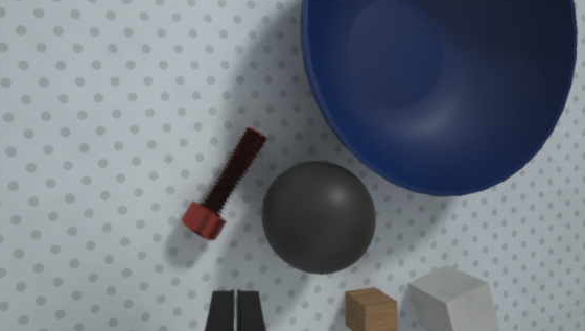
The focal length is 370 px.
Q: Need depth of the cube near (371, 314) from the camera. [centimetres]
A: 26.1
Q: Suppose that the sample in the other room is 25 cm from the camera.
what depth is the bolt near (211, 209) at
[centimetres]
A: 22.1
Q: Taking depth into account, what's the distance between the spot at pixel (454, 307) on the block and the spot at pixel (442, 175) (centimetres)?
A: 9
